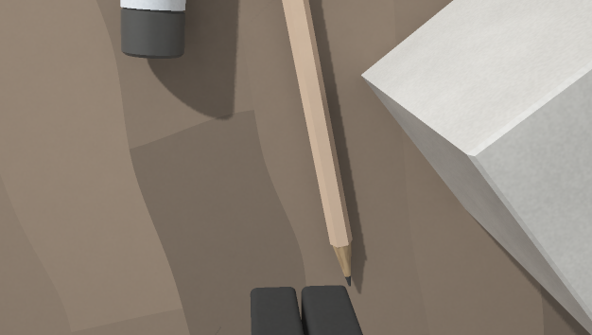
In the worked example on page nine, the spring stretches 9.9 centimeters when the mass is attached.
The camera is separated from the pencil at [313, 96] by 17 centimeters.
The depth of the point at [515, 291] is 21 centimeters.
